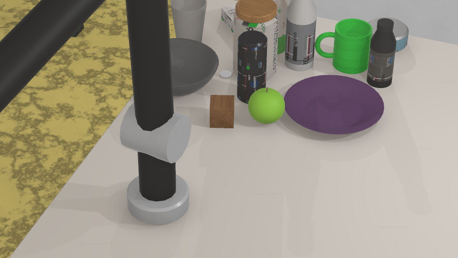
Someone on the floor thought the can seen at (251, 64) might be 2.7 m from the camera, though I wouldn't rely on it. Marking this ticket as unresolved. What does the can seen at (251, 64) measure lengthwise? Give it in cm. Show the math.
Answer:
Depth ≈ 203.9 cm
Endpoints: (251, 95), (252, 30)
Size in pixels = √((252 - 251)² + (95 - 30)²) = 65 px
Focal length ≈ 1120 px
Physical size = depth × size in pixels / focal length = 203.9 × 65 / 1120 = 11.8 cm
